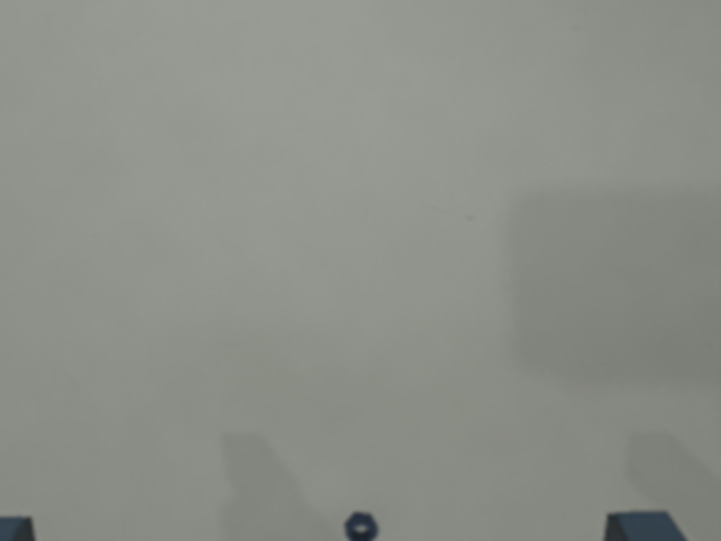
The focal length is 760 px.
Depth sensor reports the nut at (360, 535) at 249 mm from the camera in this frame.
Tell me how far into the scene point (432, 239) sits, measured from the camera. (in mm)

The camera is 205 mm from point (432, 239).

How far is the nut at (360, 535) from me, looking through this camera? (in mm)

The camera is 249 mm from the nut at (360, 535).

